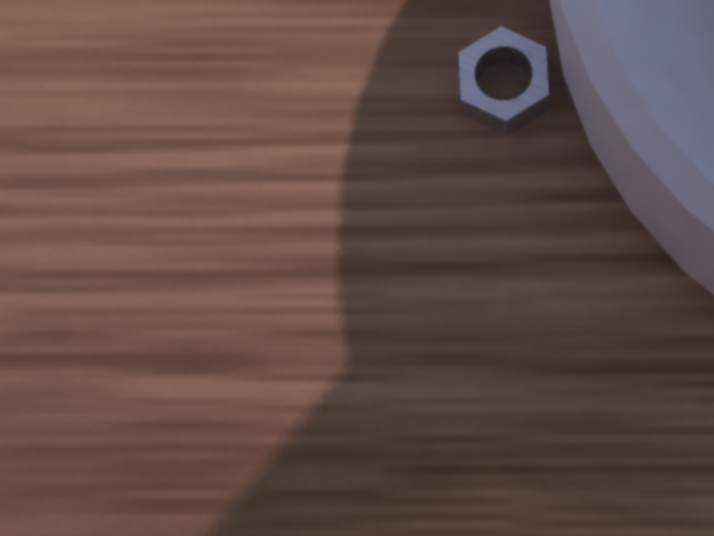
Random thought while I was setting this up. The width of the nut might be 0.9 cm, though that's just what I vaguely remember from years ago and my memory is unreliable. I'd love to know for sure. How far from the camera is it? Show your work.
Physical span ~ 1.3 cm
Edges: (461, 83), (548, 78)
Apparent span = sqrt((548 - 461)**2 + (83 - 78)**2) = 87 px
Focal length ~ 3190 px
Distance = focal length * physical span / apparent span = 3190 * 1.3 / 87 = 47.7 cm
